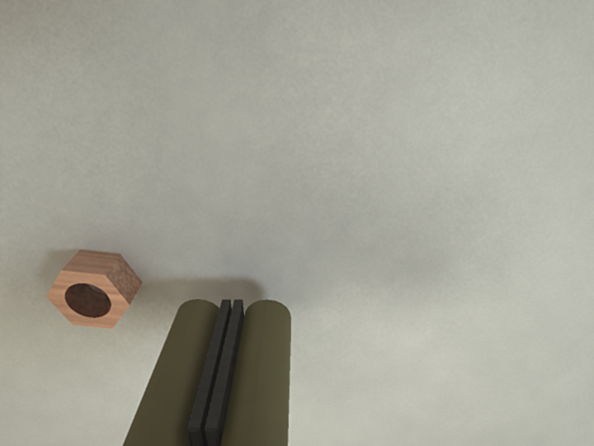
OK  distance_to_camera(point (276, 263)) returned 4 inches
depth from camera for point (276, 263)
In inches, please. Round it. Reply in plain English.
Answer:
4 inches from the camera.
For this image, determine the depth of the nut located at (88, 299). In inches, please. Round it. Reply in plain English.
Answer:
It's 4 inches away.
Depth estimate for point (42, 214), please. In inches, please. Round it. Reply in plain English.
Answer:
4 inches.
